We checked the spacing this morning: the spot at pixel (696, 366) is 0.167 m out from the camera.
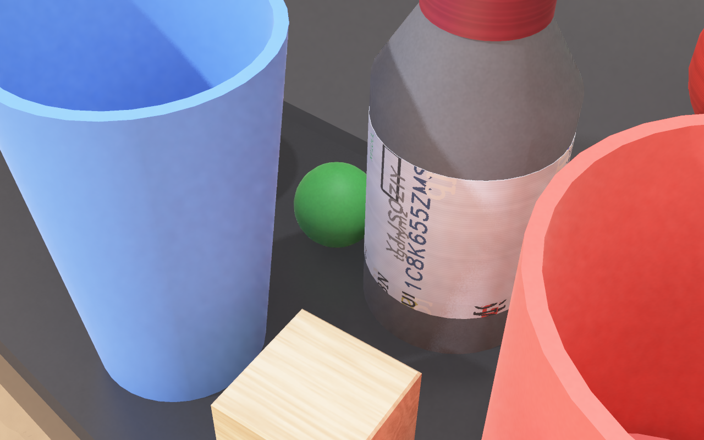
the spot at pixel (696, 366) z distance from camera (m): 0.167
